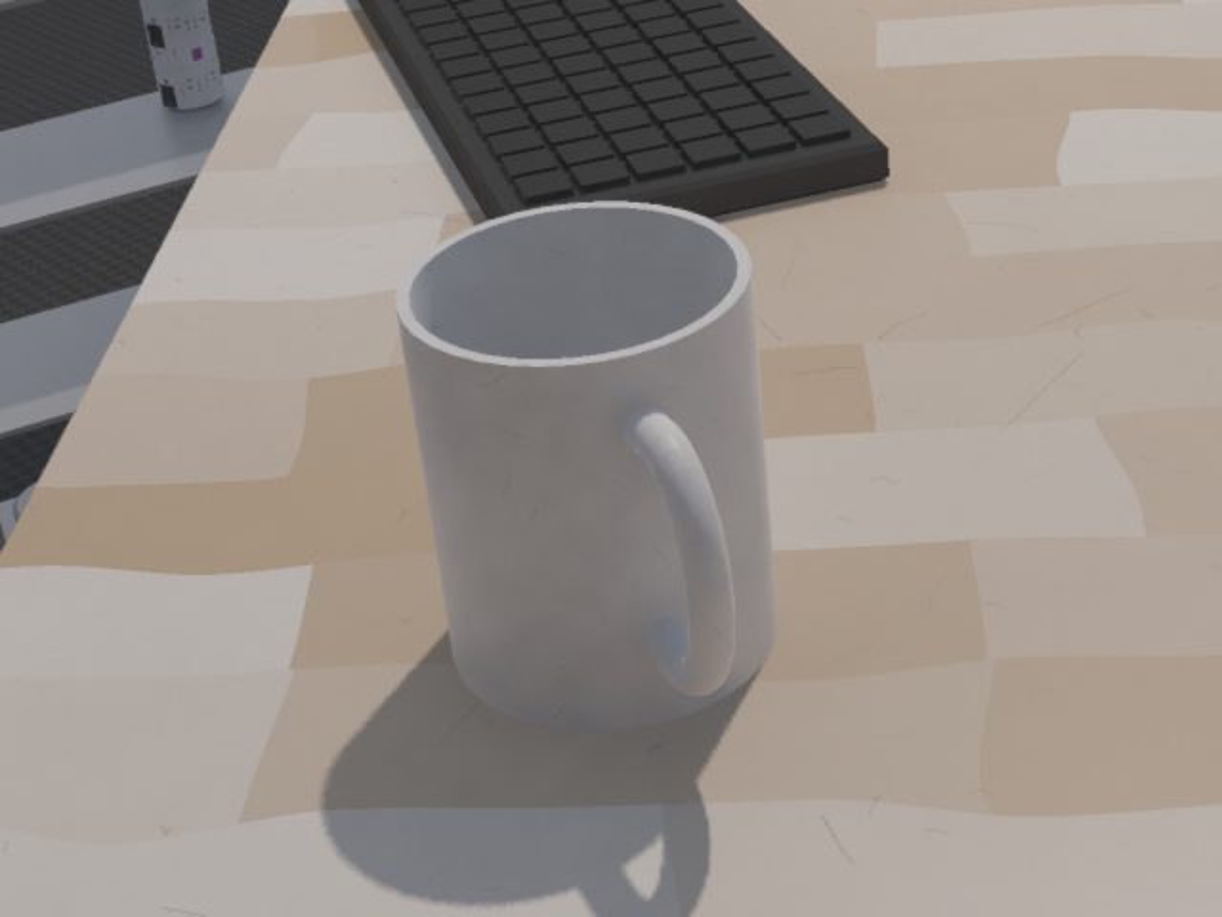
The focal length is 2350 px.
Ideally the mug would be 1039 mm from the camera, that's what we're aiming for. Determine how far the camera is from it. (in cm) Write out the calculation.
Real size ~ 7.7 cm
Edge pixels: (424, 479), (765, 454)
Size in pixels = sqrt((765 - 424)**2 + (479 - 454)**2) = 342 px
Distance = focal length * real size / size in pixels = 2350 * 7.7 / 342 = 52.9 cm
